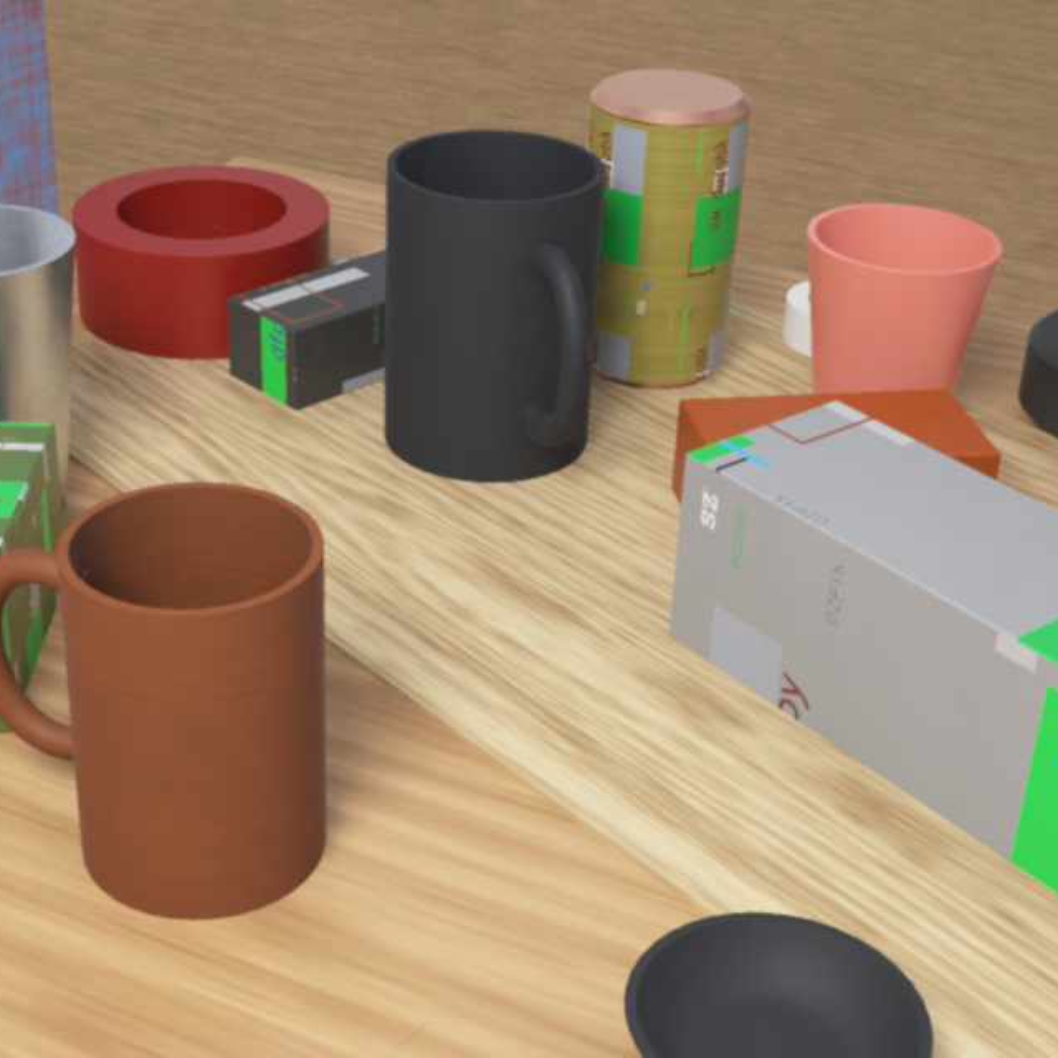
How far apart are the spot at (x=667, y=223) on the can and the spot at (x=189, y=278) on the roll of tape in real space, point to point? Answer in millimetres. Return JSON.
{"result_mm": 203}
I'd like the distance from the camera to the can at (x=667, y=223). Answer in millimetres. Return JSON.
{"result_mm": 798}
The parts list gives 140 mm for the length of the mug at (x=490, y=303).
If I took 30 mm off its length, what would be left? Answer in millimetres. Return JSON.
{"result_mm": 110}
